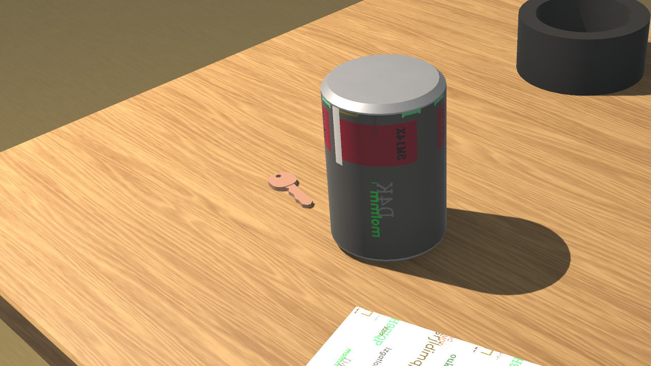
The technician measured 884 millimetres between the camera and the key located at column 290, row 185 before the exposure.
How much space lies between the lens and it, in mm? 884
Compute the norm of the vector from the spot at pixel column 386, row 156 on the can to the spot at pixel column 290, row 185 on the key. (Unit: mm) 175
